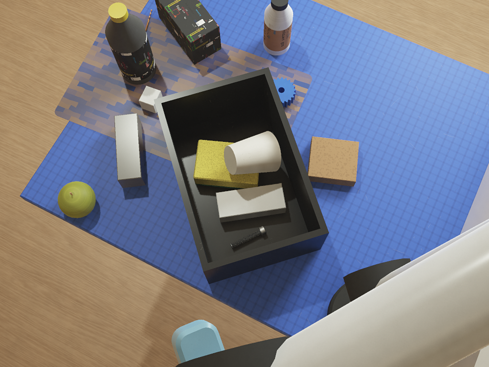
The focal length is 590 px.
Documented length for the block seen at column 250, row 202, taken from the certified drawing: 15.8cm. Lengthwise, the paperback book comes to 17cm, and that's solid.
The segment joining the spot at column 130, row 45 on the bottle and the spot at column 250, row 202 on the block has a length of 46.4cm.
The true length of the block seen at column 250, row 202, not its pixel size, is 15.8cm.
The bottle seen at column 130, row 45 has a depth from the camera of 137cm.
